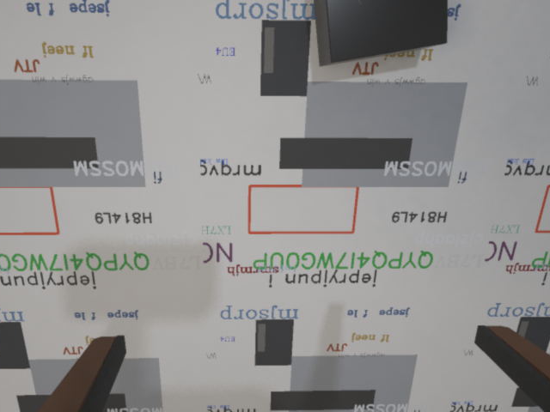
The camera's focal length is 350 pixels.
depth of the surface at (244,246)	21 centimetres.
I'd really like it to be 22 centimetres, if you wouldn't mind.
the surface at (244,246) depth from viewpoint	21 centimetres.
